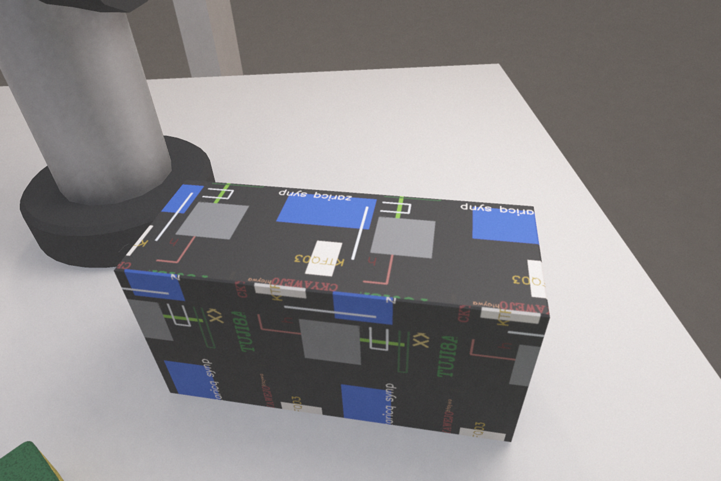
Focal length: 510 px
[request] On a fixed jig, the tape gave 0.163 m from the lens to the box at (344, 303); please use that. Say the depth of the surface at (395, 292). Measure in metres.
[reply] ~0.16 m
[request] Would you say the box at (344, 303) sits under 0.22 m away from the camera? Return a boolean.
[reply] true
